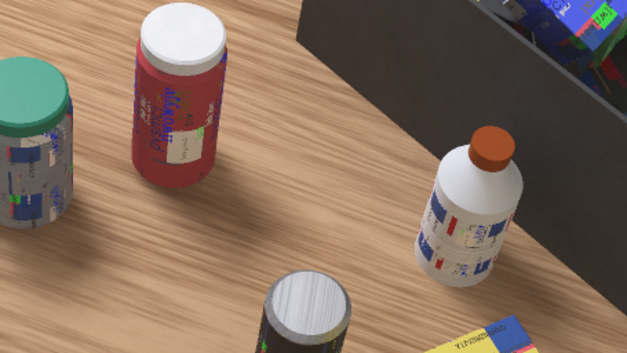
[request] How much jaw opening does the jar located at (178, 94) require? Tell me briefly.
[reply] Looks like 60 millimetres.
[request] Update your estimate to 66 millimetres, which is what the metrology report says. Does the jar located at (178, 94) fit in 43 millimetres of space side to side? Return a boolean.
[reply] False
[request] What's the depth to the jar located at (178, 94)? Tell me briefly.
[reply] 1092 millimetres.
